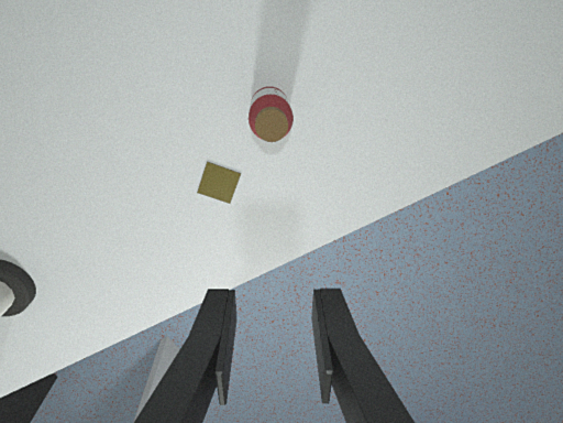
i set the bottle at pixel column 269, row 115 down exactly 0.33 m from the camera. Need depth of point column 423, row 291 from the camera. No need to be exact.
1.75 m
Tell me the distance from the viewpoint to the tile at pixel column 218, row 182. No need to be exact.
0.47 m
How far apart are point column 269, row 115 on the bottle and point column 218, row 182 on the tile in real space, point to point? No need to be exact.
0.16 m
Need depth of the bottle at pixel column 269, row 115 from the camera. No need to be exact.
0.33 m
